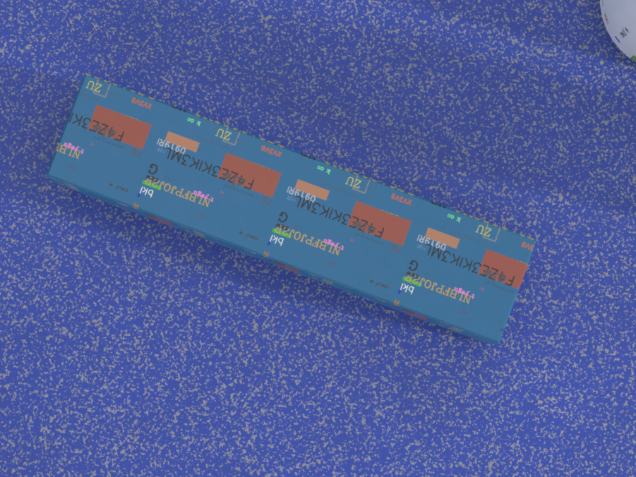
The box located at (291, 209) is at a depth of 809 mm.
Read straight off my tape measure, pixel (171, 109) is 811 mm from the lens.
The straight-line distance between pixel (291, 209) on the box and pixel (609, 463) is 173 mm.
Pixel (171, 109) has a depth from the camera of 811 mm.
